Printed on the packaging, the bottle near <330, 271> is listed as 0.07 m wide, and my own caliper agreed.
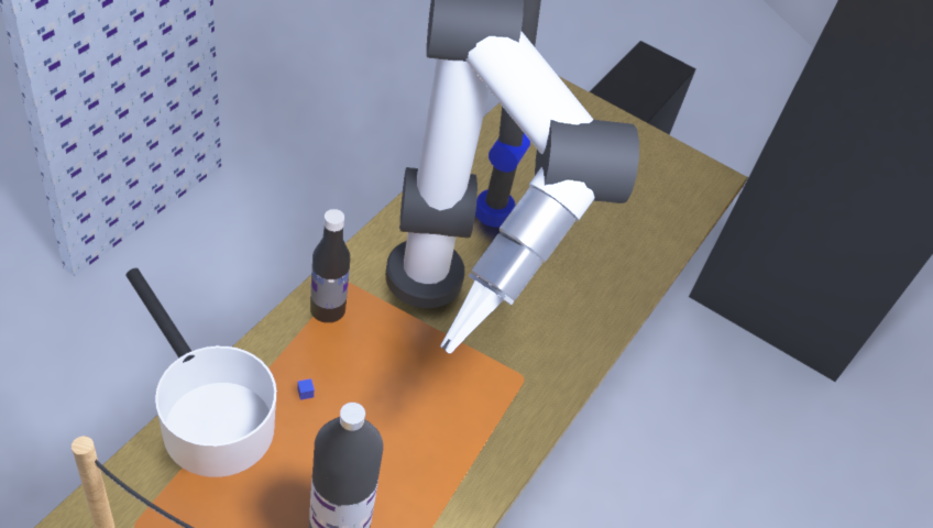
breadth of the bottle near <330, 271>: 0.07 m
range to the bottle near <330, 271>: 1.97 m
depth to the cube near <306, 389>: 1.95 m
